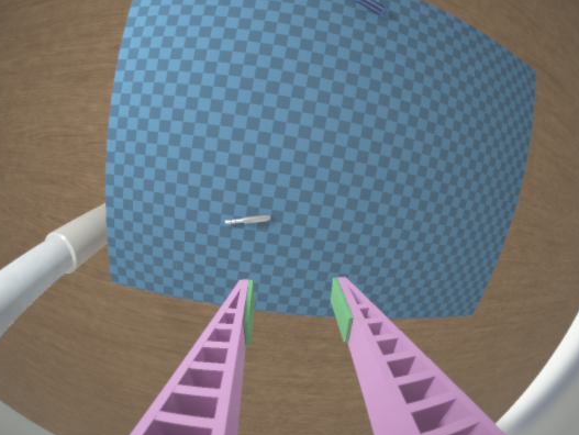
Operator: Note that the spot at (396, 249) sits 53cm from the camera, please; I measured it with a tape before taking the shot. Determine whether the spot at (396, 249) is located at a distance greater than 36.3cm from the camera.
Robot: Yes
